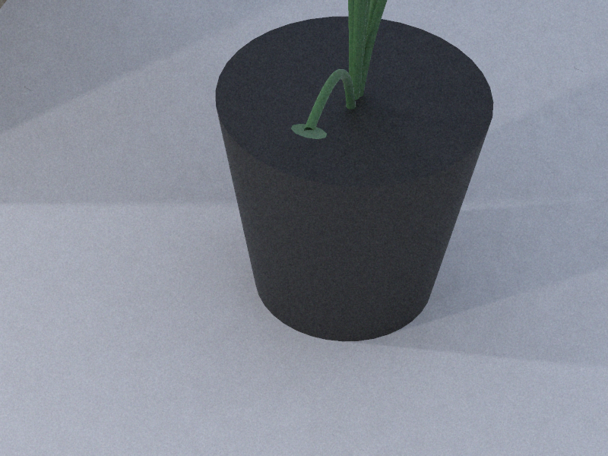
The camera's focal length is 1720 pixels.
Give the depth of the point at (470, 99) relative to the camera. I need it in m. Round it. Around 0.77 m.
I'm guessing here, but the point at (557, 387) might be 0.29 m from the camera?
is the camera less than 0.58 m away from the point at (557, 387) Nope.
